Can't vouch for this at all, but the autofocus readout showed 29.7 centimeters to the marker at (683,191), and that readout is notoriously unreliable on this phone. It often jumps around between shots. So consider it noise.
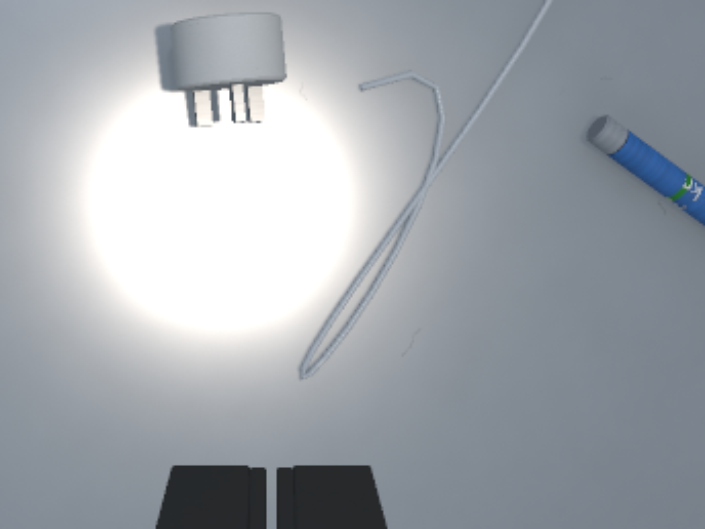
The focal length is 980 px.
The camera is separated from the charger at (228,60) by 36.3 centimeters.
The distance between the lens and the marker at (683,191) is 45.7 centimeters.
